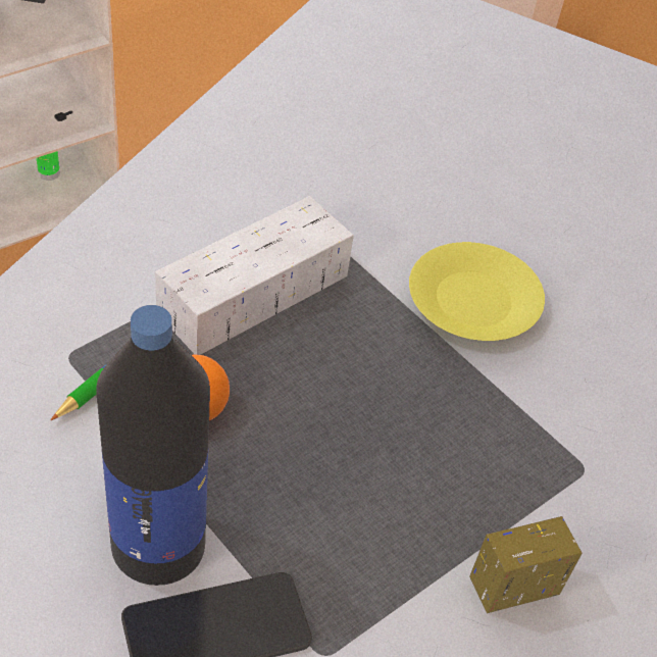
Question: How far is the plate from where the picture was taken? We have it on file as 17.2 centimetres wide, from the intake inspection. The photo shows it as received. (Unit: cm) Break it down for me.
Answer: Real size = 17.2 cm (from the question)
Edges: (410, 274), (542, 307)
Size in pixels = sqrt((542 - 410)^2 + (307 - 274)^2) = 136 px
Focal length ≈ 1130 px
Depth = focal length * real size / size in pixels = 1130 * 17.2 / 136 = 142.9 cm
